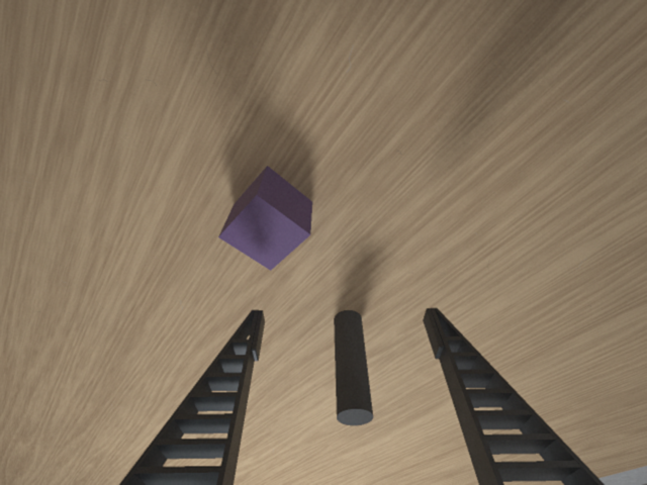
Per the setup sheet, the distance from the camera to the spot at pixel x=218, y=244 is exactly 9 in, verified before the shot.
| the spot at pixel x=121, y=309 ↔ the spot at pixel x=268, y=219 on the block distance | 8 in |
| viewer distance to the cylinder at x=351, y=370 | 9 in |
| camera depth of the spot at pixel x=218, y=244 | 9 in |
